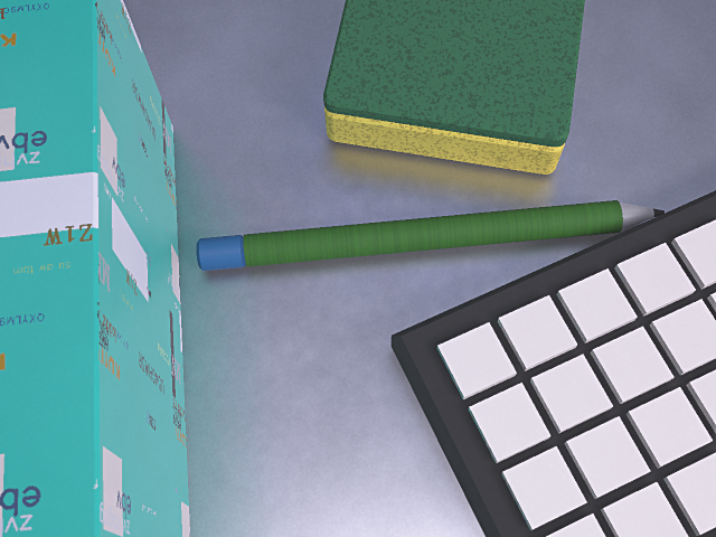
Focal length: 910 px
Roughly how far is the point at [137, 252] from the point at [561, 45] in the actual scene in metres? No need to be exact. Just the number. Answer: 0.14
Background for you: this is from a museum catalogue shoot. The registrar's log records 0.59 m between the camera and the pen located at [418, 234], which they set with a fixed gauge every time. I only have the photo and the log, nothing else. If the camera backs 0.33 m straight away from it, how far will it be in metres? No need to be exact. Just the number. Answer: 0.92
